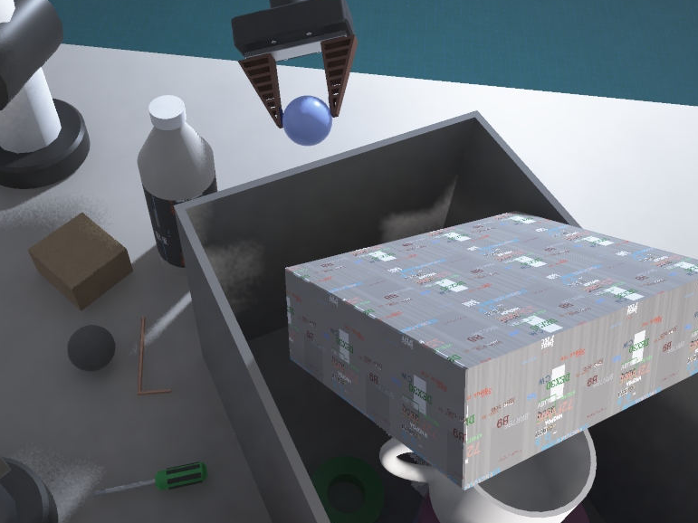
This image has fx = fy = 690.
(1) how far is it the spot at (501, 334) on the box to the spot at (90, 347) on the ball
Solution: 16.5 in
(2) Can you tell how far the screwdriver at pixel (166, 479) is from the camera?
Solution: 22.8 in
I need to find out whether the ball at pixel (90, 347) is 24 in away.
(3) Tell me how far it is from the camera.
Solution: 24.3 in
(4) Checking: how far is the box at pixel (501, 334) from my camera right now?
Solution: 13.2 in
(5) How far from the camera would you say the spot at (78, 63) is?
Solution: 35.7 in
